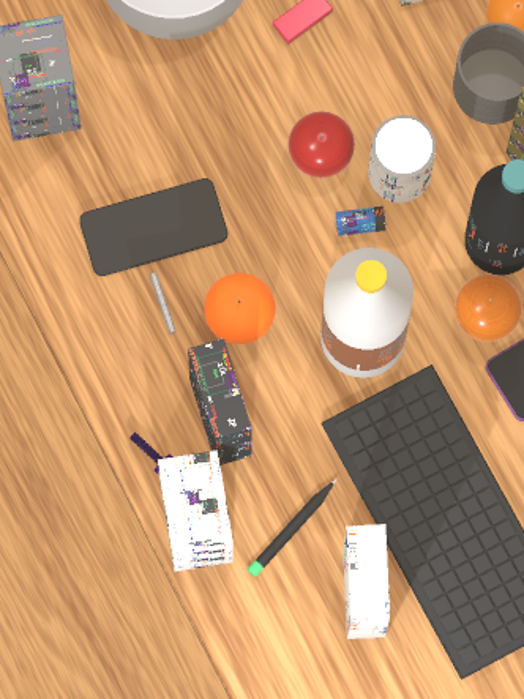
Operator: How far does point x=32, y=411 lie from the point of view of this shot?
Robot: 5.55 m
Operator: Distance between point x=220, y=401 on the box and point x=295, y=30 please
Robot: 0.46 m
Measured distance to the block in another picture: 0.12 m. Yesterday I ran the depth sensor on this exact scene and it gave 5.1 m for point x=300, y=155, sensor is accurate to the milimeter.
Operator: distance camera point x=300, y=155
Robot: 5.1 m
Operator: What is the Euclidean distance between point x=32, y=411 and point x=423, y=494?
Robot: 1.04 m
